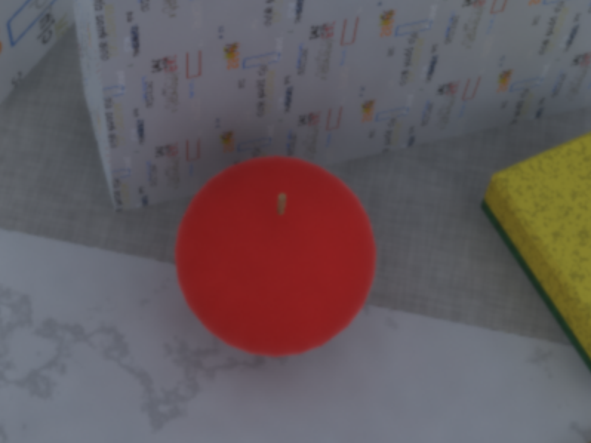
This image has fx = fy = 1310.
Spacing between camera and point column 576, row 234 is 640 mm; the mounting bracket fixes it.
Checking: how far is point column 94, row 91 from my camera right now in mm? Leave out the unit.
620

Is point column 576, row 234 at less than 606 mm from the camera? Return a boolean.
False

